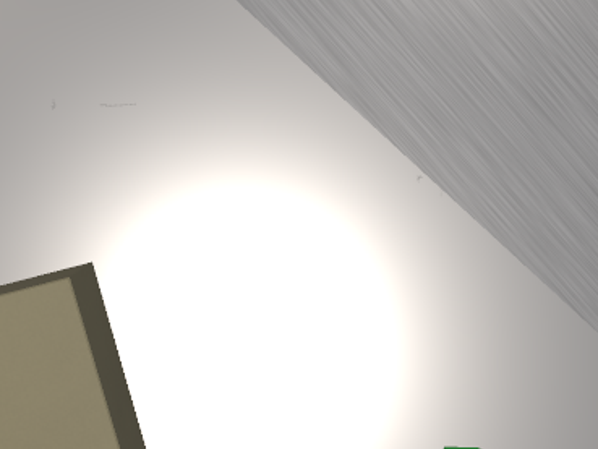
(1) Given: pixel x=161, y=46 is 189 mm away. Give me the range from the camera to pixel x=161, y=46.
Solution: 189 mm
